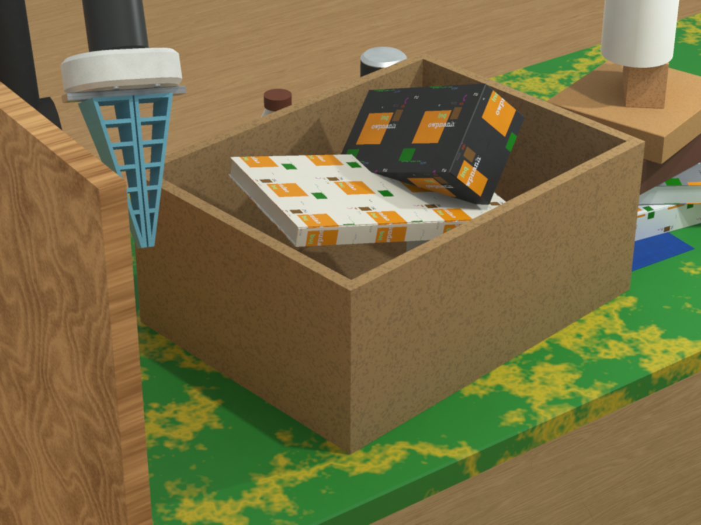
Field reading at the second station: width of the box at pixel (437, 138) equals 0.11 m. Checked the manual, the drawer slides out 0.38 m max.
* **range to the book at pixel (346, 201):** 1.65 m
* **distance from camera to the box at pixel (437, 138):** 1.68 m
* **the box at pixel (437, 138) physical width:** 0.11 m
